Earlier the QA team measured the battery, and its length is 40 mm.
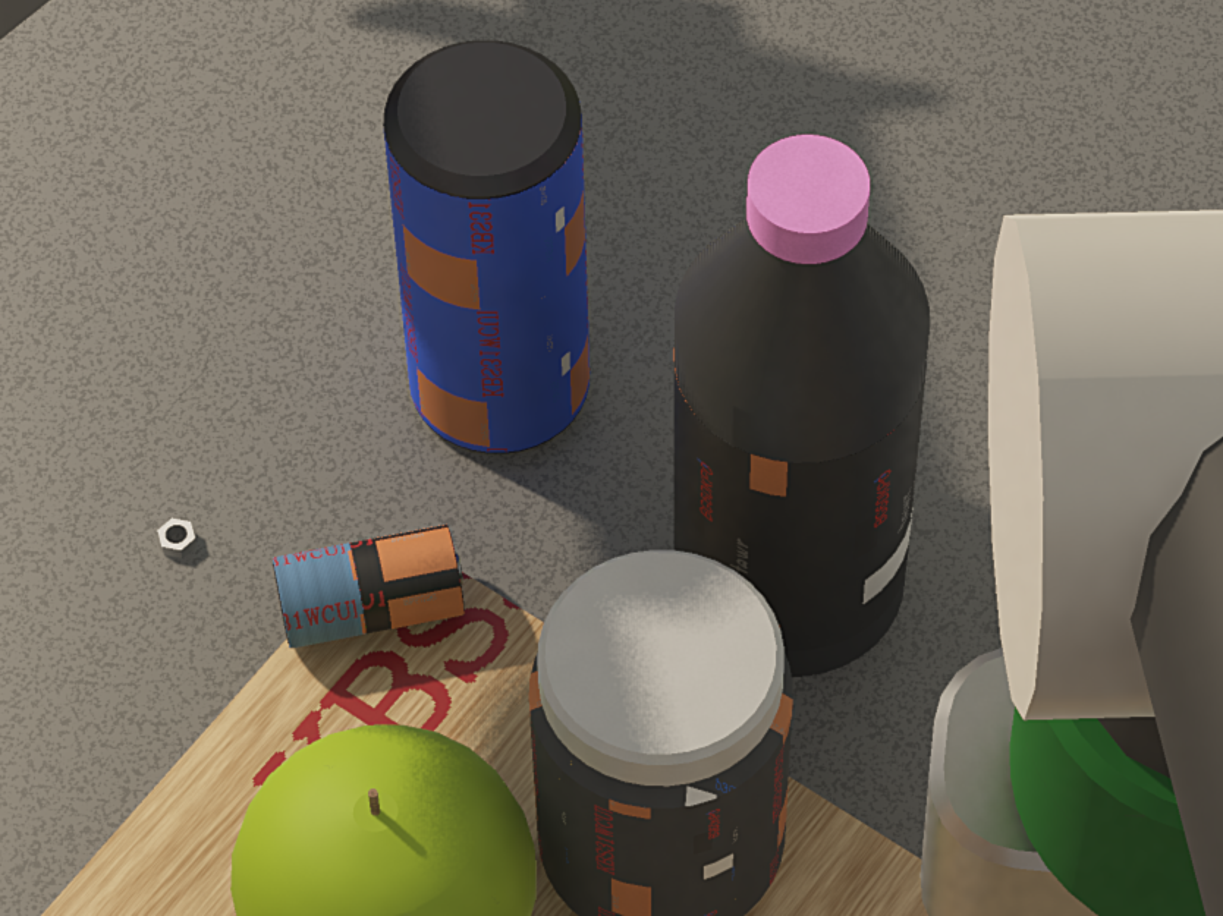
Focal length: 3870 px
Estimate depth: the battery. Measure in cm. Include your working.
True span = 4.0 cm, as given
Opposite edges: (281, 603), (461, 568)
Span in the image = √((461 − 281)² + (603 − 568)²) = 183 px
Distance = focal length × true span / span in the image = 3870 × 4.0 / 183 = 84.6 cm
